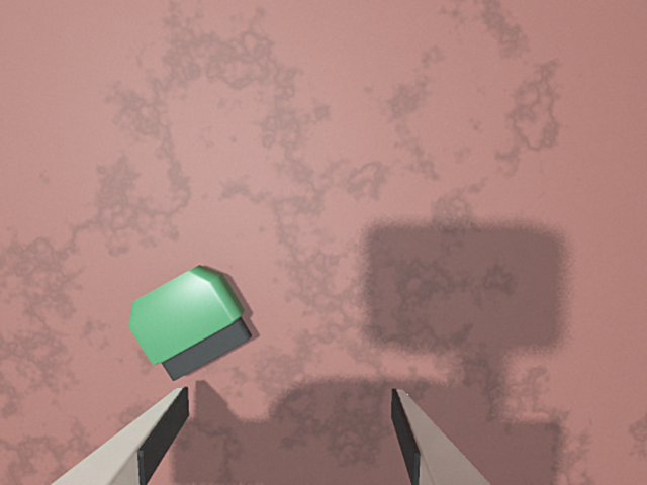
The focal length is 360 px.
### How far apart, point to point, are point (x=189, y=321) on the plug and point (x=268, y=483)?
6.5 centimetres.

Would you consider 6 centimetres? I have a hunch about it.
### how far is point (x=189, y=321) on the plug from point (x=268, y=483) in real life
6.5 centimetres.

